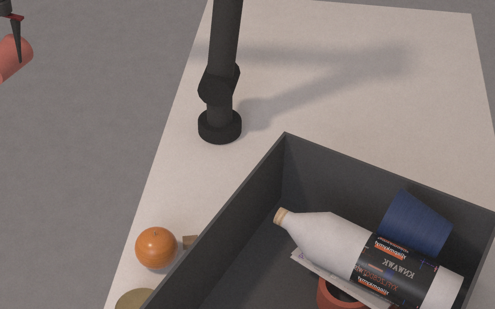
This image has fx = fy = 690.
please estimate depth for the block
1262 millimeters
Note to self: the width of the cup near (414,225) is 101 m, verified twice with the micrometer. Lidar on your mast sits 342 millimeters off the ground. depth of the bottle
1075 millimeters
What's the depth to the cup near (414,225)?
1087 millimeters
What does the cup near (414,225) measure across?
101 m can't be right. It looks like about 101 millimeters.
